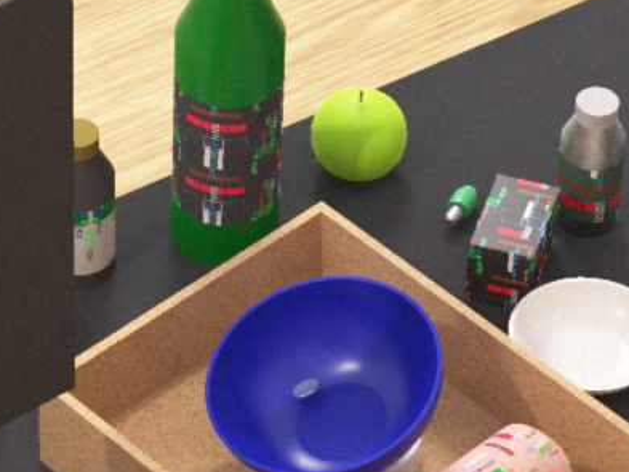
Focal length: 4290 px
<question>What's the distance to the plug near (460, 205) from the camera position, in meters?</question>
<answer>Approx. 3.05 metres</answer>
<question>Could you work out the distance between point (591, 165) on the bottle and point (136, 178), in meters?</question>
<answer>Approx. 1.17 metres</answer>
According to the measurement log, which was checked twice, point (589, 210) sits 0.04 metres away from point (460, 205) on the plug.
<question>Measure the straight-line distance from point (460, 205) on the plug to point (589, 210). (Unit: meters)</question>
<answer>0.04 metres</answer>
